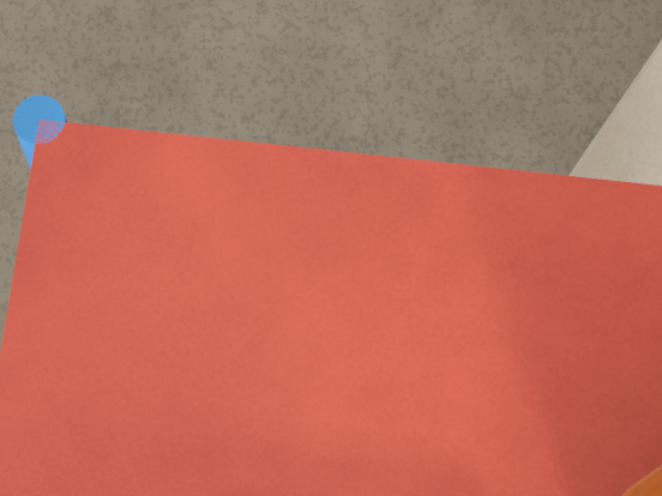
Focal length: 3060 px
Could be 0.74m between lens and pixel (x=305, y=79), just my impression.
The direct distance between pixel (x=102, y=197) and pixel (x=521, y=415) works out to 0.09m.
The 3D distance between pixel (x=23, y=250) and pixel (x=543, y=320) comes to 0.1m.
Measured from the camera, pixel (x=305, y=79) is 2.3m away.
